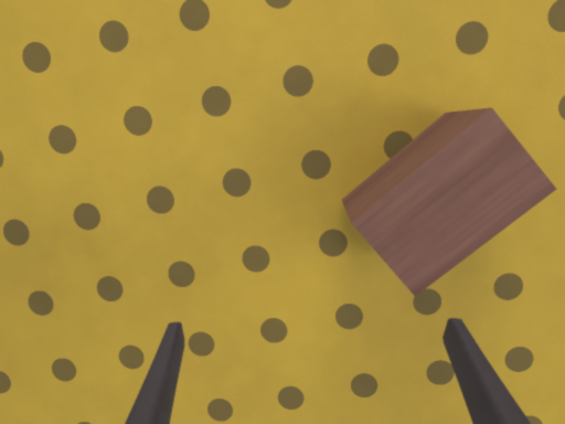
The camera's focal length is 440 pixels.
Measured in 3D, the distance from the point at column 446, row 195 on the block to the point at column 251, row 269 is 9.5 cm.
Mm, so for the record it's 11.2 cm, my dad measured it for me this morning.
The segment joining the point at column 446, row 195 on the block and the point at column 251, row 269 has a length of 11.2 cm.
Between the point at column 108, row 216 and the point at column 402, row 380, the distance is 18.4 cm.
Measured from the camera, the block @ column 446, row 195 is 16.6 cm away.
